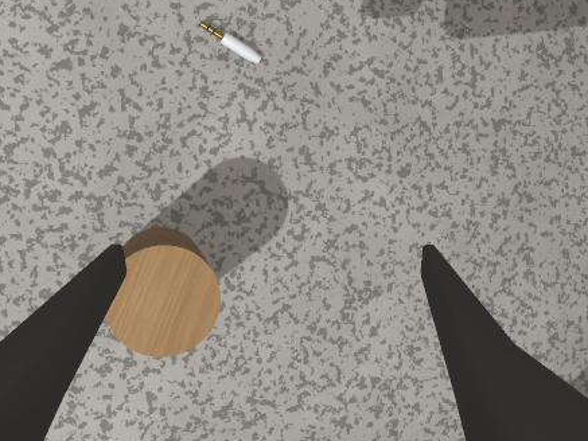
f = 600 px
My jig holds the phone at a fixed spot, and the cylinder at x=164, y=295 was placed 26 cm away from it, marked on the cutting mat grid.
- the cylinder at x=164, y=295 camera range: 26 cm
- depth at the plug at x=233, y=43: 32.8 cm
